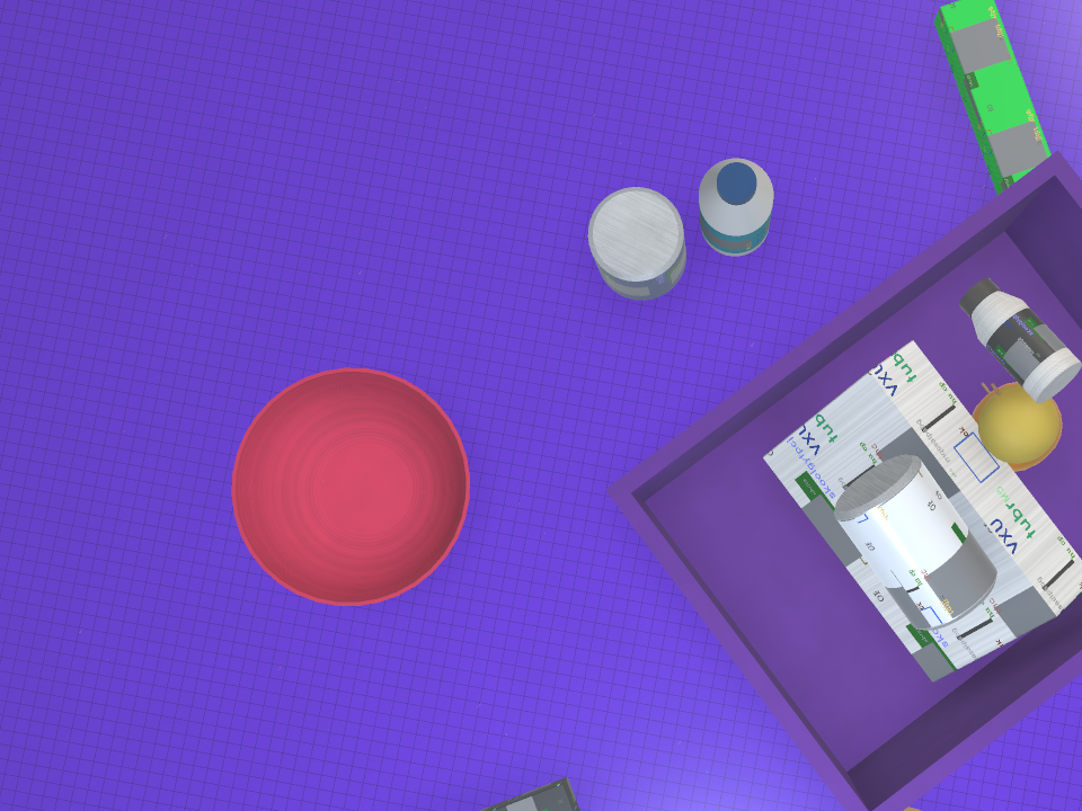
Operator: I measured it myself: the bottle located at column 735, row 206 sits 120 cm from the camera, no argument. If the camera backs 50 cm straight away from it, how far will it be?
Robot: 170 cm.
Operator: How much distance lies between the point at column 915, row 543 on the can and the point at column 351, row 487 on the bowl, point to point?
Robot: 45 cm.
